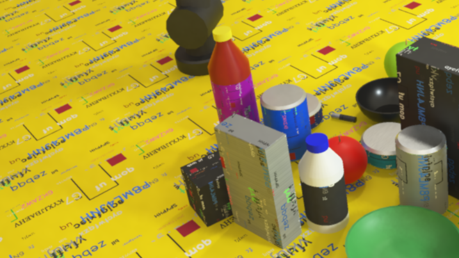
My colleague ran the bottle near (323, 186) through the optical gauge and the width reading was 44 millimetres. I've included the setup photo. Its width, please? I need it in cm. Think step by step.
Physical size ≈ 4.4 cm (from the question)
Answer: 4.4 cm
